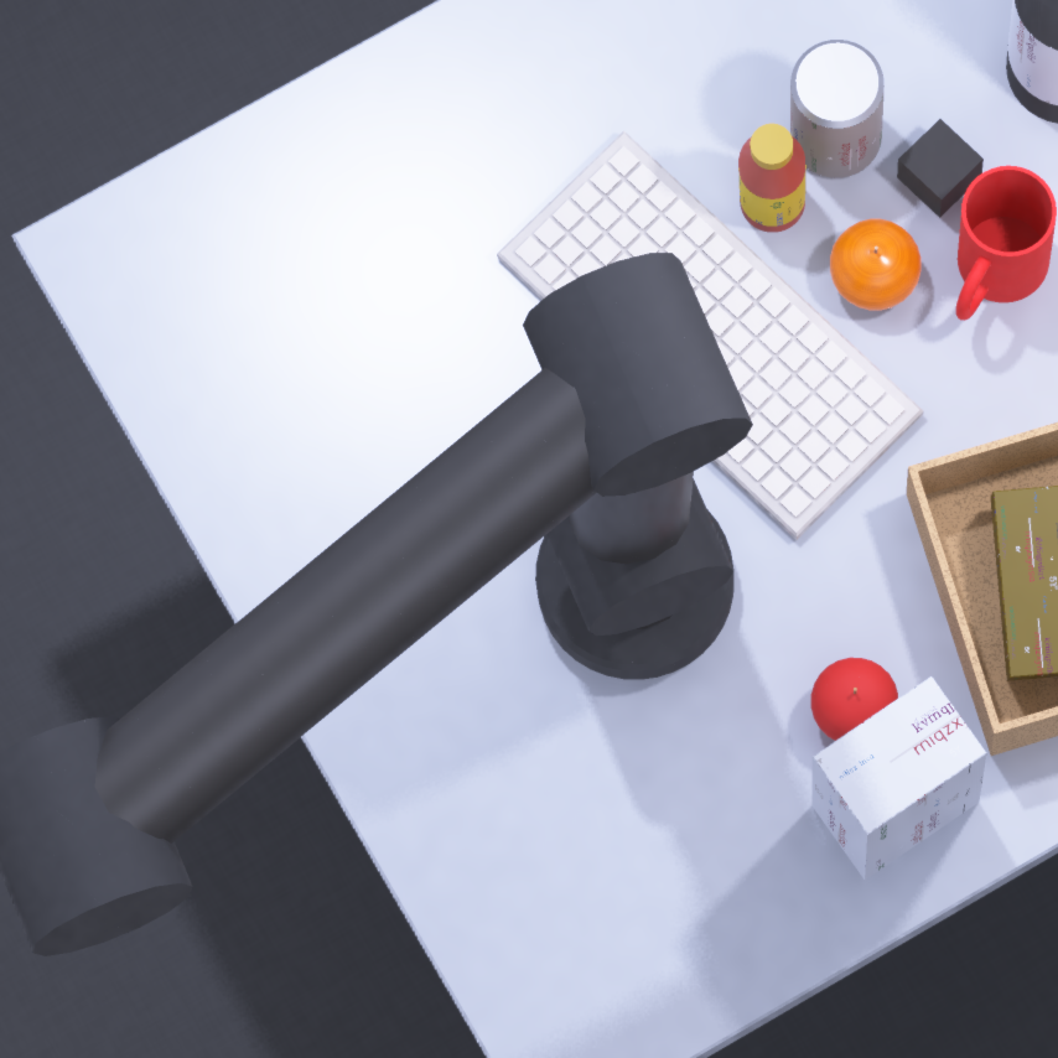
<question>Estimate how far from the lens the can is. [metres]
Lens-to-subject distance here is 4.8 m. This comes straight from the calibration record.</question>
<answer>4.8</answer>
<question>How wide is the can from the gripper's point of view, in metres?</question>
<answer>0.08</answer>
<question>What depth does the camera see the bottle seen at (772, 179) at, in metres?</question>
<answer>4.8</answer>
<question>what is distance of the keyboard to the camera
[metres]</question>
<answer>4.89</answer>
